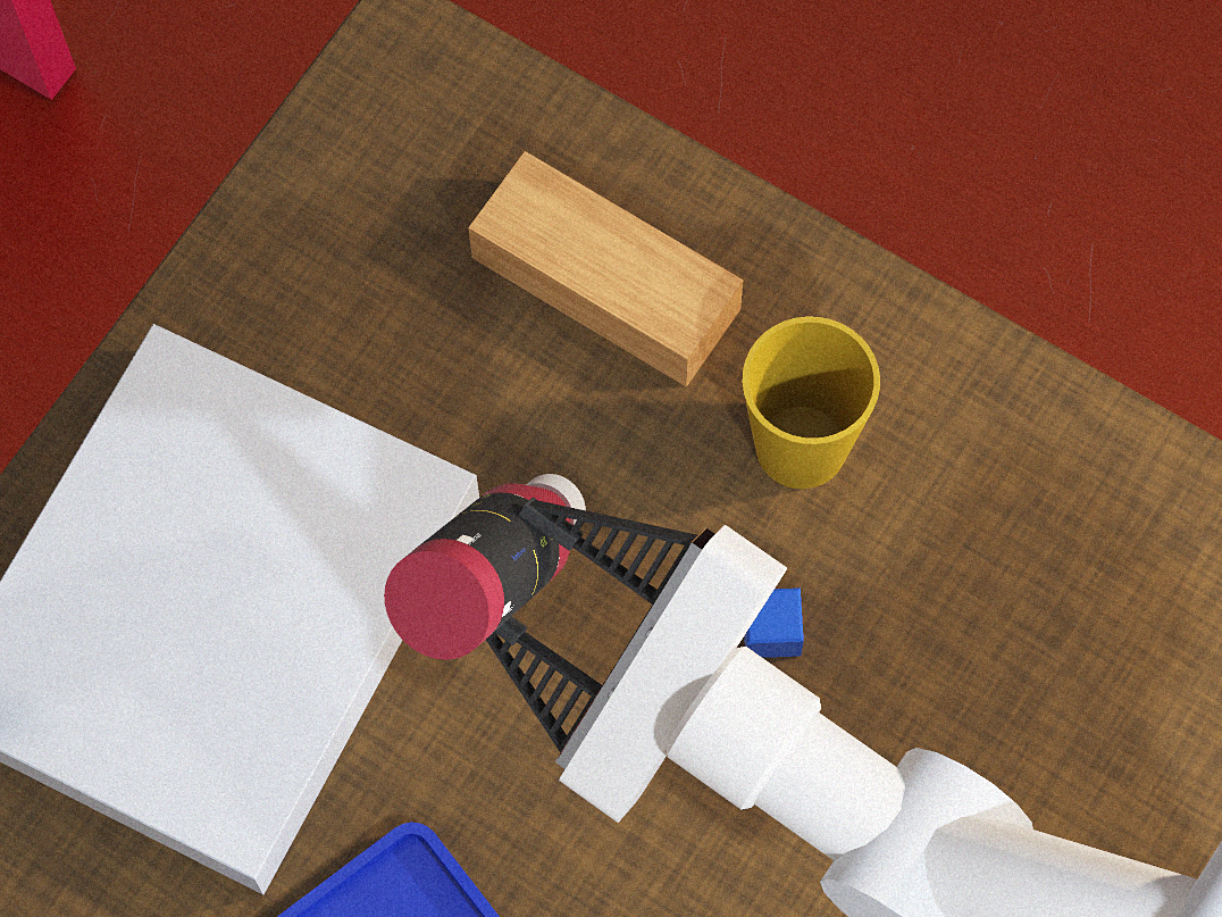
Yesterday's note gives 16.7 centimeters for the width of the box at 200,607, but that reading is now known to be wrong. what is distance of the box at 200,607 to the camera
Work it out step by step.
Actual size ≈ 18.7 cm
Edges: (40, 513), (373, 692)
Size in the image = √((373 − 40)² + (692 − 513)²) = 378 px
Focal length ≈ 2920 px
Distance from the camera = focal length × actual size / size in the image = 2920 × 18.7 / 378 = 144.5 cm
